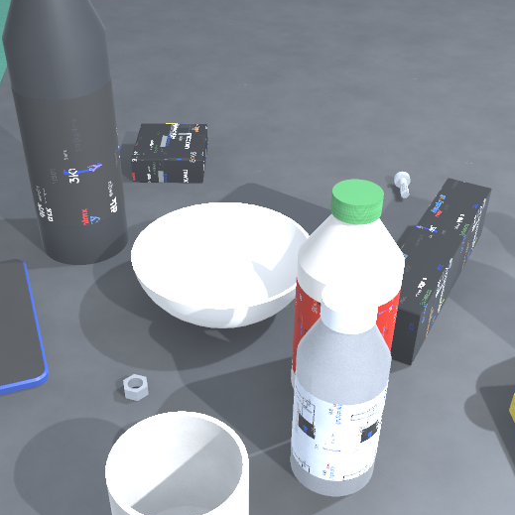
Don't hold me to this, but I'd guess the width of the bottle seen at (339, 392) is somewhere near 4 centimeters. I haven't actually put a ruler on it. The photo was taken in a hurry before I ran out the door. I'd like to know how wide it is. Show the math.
Distance from the camera ≈ 42.2 cm
Opposite edges: (295, 384), (386, 391)
Size in pixels = √((386 − 295)² + (391 − 384)²) = 91 px
Focal length ≈ 760 px
True size = distance from the camera × size in pixels ÷ focal length = 42.2 × 91 ÷ 760 = 5.1 cm
